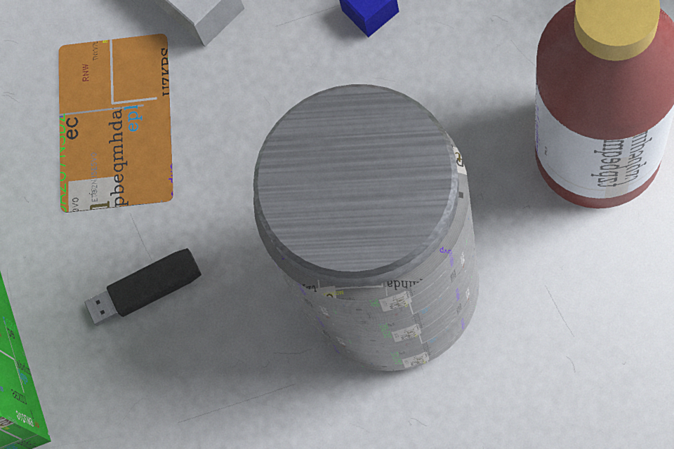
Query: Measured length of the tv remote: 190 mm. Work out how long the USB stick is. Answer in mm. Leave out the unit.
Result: 53
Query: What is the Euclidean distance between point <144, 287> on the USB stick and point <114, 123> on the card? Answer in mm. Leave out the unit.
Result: 86
